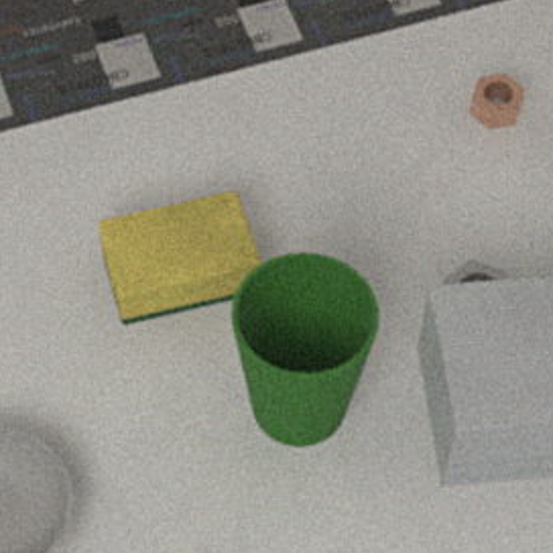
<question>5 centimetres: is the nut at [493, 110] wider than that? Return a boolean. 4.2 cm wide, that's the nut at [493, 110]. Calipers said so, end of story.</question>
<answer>false</answer>
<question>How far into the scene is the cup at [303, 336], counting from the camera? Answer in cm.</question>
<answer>121.7 centimetres</answer>
